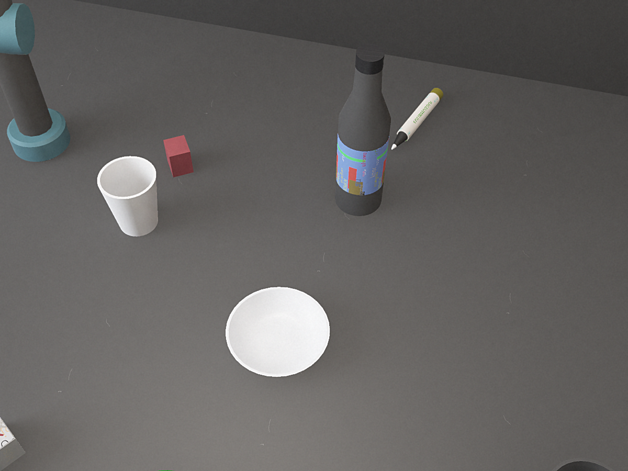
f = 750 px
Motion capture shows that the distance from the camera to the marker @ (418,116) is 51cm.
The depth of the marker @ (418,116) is 51cm.
